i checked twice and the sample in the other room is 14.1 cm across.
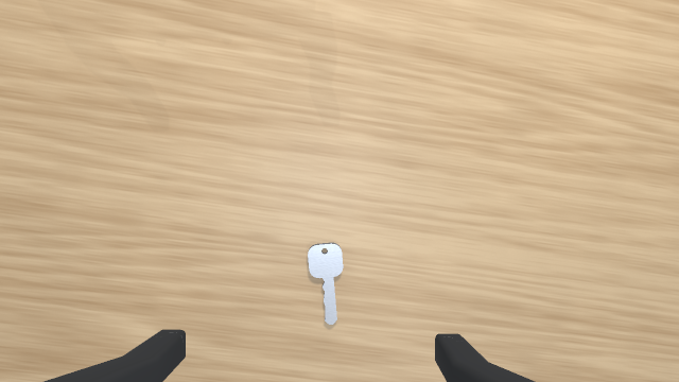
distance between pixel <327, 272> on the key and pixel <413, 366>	9.3 cm.
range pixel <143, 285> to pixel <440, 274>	19.9 cm.
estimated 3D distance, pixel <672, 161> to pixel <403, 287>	20.4 cm.
